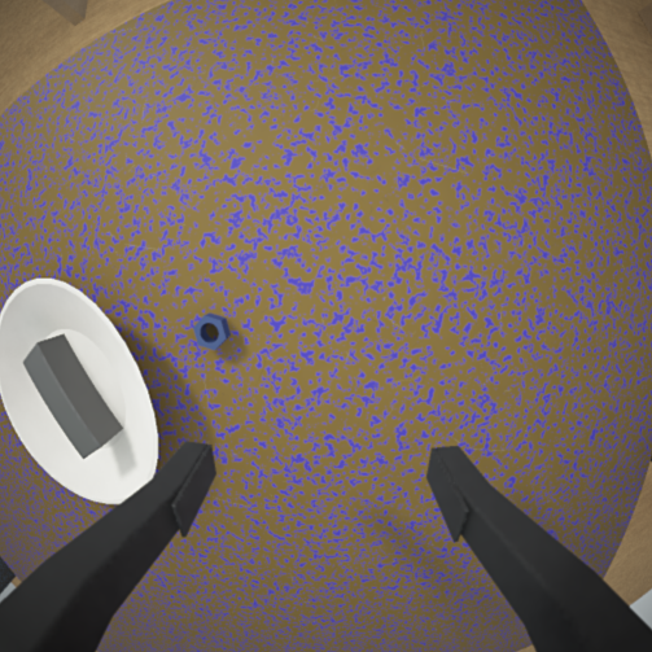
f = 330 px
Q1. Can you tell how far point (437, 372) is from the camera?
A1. ~6.6 in

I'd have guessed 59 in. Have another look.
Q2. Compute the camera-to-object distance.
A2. ~6.6 in

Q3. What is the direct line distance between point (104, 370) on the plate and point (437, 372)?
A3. ~7.7 in

